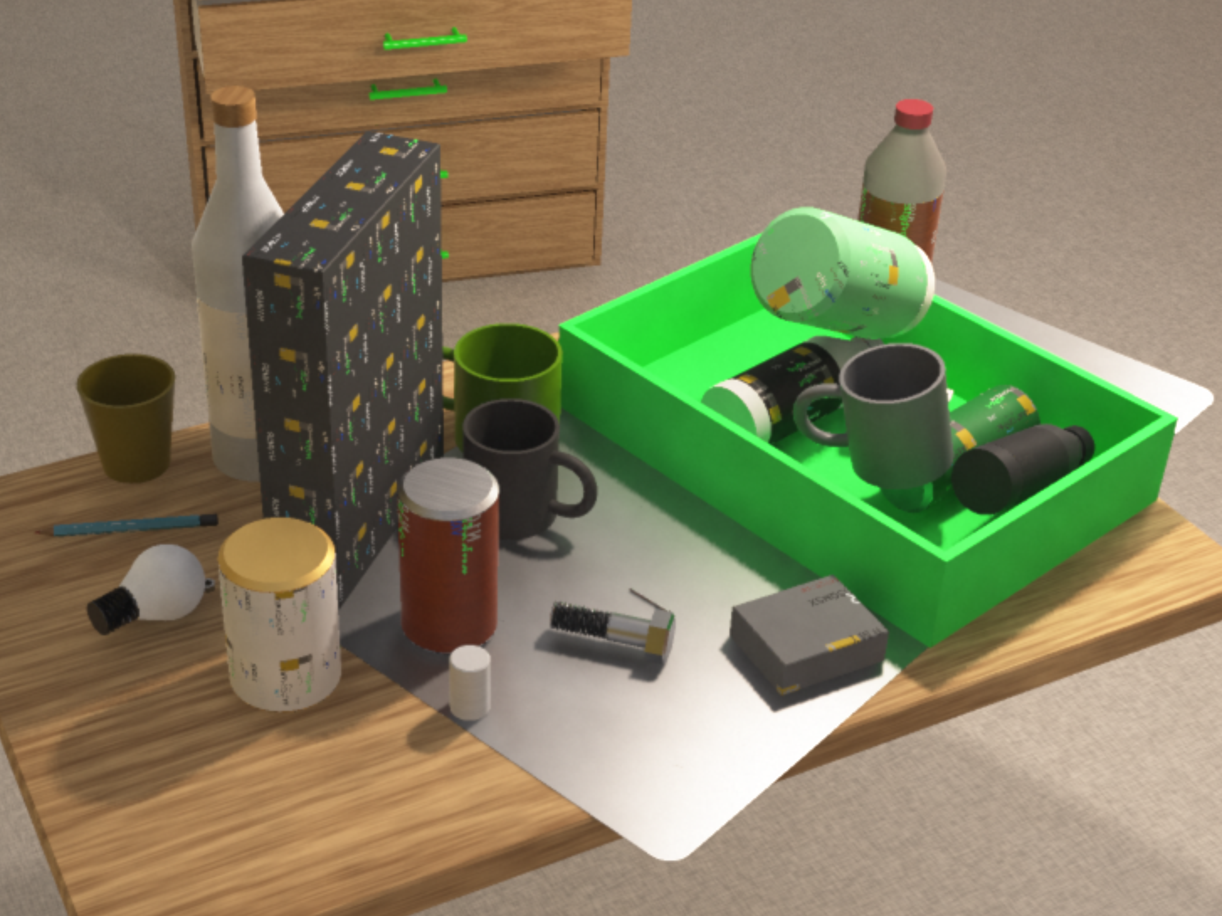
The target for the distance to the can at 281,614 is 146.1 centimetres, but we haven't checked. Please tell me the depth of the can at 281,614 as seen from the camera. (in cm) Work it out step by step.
True span ≈ 7.1 cm
Edges: (225, 618), (337, 611)
Apparent span = √((337 - 225)² + (618 - 611)²) = 112 px
Focal length ≈ 1910 px
Depth = focal length · true span / apparent span = 1910 · 7.1 / 112 = 121.1 cm
